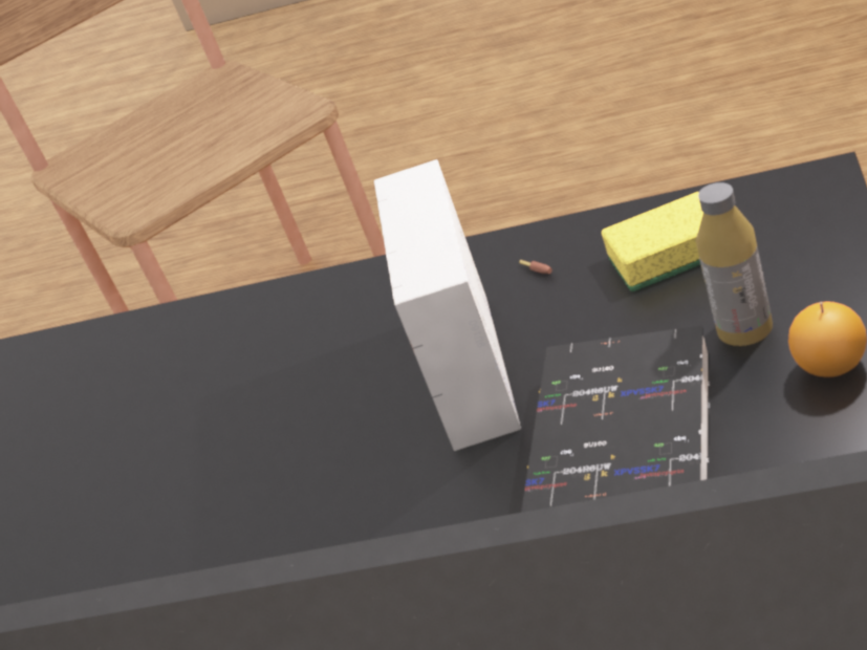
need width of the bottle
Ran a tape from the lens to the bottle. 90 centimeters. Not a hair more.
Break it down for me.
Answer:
Depth ~ 90.0 cm, as given
Edges: (703, 270), (758, 258)
Size in pixels = sqrt((758 - 703)**2 + (270 - 258)**2) = 56 px
Focal length ~ 1370 px
Real size = depth * size in pixels / focal length = 90.0 * 56 / 1370 = 3.7 cm
